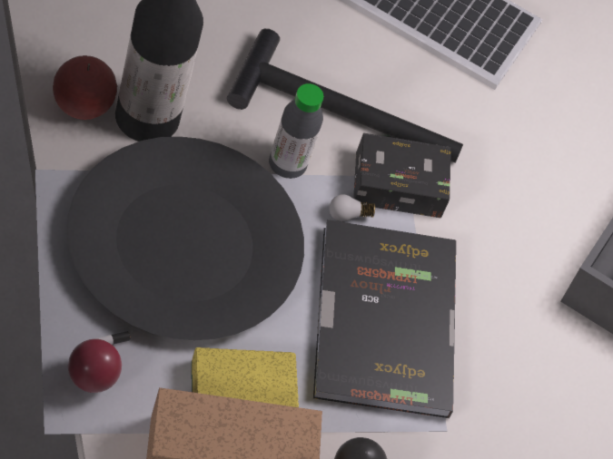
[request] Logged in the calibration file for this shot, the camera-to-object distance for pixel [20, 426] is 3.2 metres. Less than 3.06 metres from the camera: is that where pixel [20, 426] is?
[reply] no
